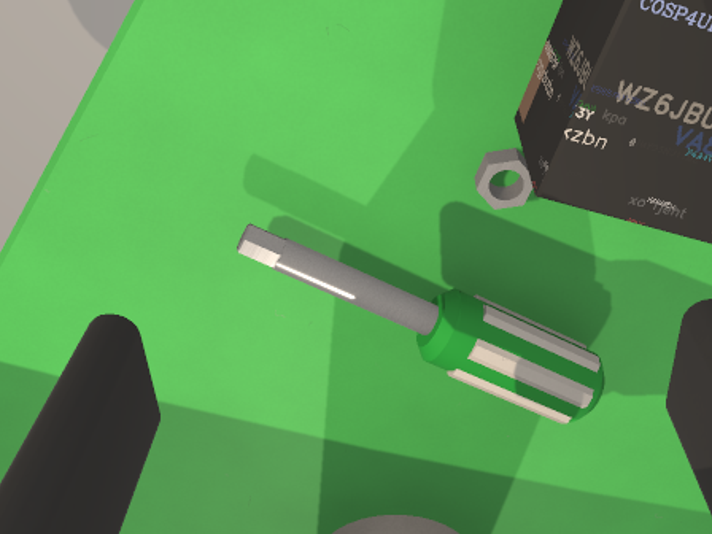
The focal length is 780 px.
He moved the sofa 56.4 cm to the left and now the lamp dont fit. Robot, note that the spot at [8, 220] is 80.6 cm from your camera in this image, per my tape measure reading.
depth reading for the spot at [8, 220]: 80.6 cm.
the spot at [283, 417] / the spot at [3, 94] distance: 64.6 cm.
